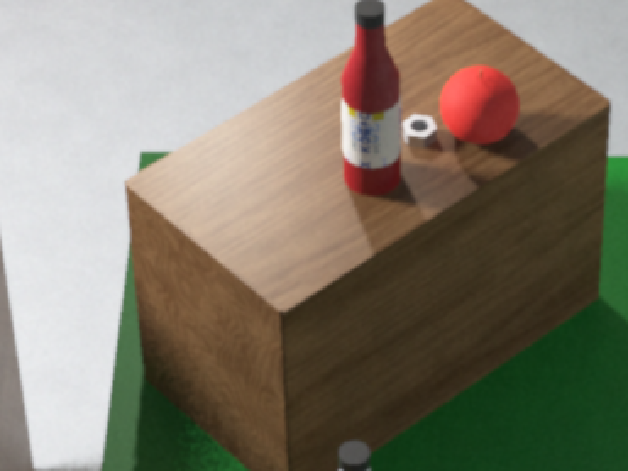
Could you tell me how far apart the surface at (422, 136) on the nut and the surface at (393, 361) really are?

0.24m

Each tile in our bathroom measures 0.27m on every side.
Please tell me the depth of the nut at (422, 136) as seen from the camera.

2.97m

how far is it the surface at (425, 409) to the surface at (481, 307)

0.13m

